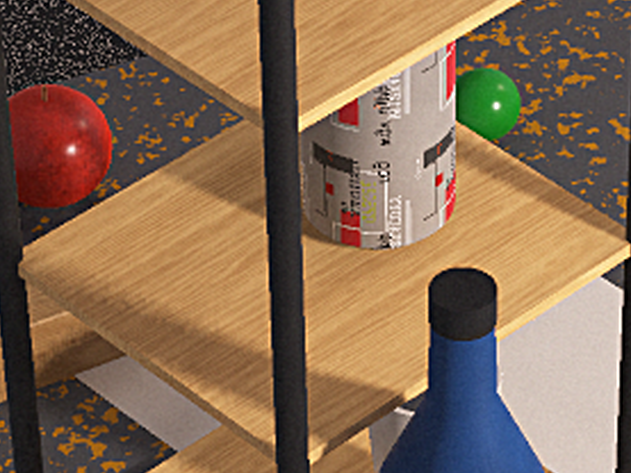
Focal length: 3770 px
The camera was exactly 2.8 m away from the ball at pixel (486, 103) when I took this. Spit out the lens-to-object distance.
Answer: 2.8 m
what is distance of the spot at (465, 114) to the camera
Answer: about 2.81 m
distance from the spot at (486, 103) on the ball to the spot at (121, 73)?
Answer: about 0.3 m
